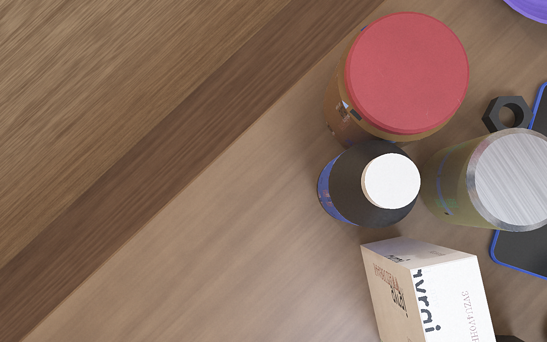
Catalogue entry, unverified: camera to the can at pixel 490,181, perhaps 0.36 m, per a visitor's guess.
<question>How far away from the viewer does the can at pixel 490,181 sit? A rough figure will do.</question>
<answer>0.35 m.</answer>
